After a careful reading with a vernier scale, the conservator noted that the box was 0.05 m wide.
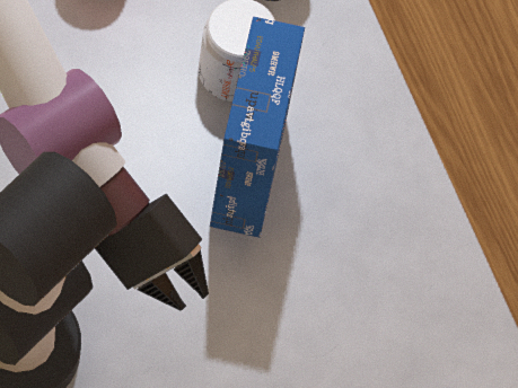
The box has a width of 0.05 m.
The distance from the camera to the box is 2.41 m.
